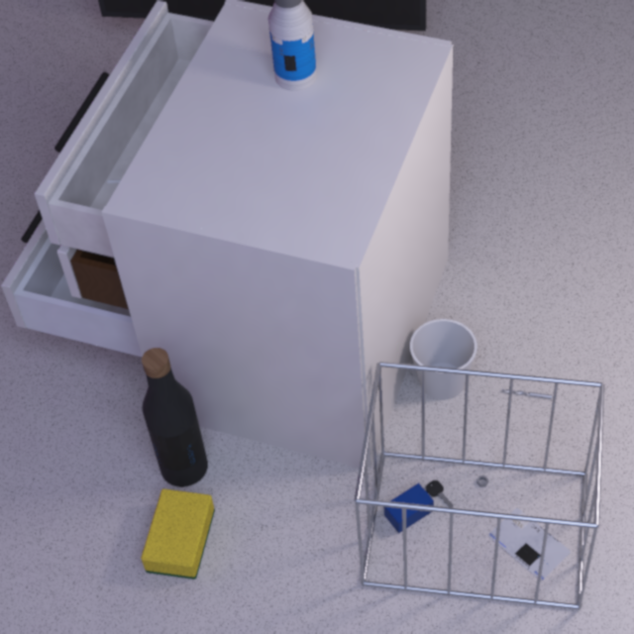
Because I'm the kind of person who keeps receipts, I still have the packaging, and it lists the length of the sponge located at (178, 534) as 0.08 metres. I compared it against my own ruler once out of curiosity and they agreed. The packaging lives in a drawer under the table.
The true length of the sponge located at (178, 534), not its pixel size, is 0.08 metres.
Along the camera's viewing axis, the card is 1.27 metres out.
